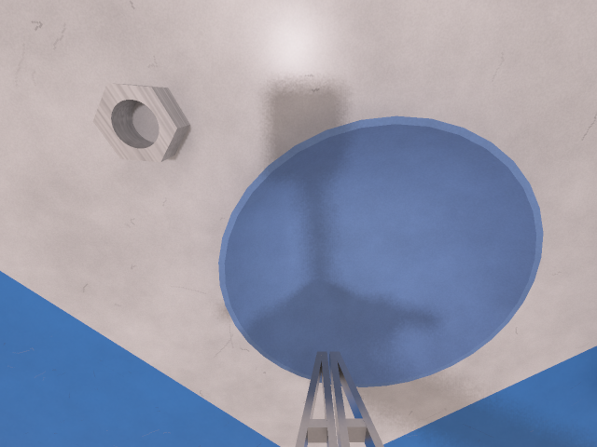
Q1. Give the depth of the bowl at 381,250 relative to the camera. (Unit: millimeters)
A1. Roughly 168 mm.

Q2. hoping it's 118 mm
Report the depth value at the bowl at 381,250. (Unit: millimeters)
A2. Roughly 168 mm.

